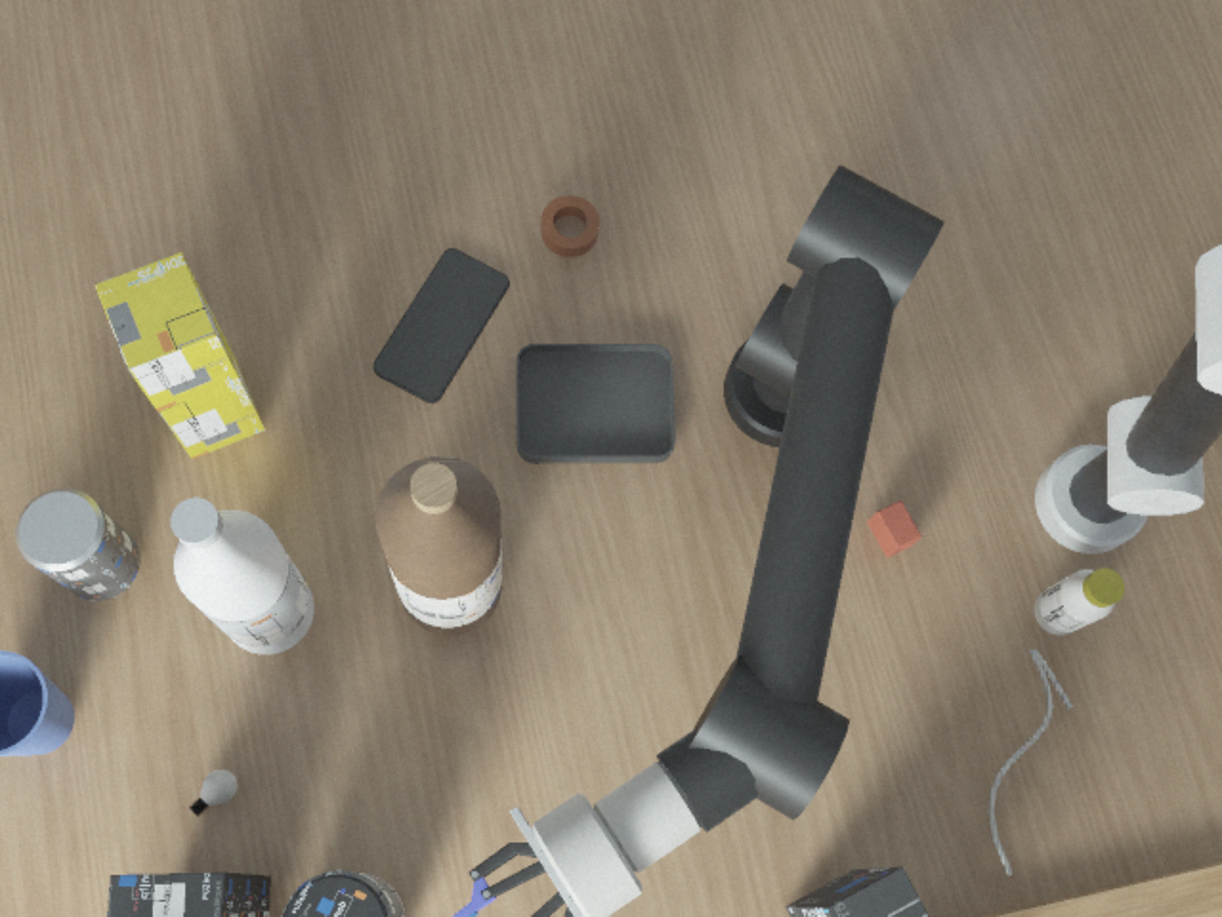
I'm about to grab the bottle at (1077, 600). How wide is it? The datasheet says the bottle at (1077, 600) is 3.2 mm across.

It looks closer to 40 mm, so I'd double-check that 3.2 mm.

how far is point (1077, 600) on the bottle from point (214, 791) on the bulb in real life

716 mm

